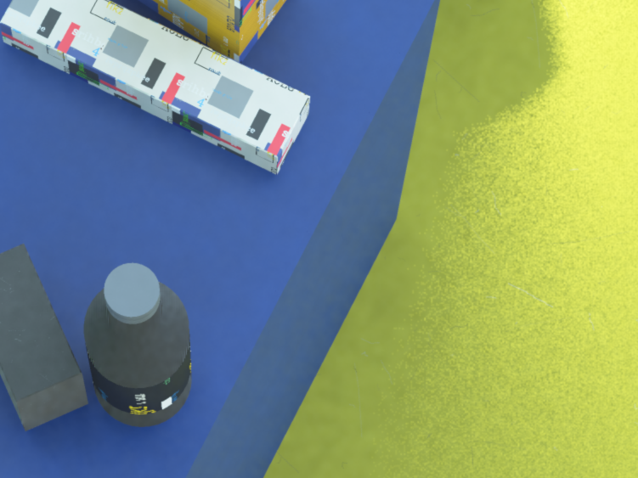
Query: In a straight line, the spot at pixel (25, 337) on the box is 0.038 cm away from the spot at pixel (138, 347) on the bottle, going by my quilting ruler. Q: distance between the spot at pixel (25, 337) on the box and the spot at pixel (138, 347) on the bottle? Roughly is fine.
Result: It looks closer to 11 cm, so I'd double-check that 0.038 cm.
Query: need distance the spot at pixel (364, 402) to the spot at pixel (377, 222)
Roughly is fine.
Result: 19 cm
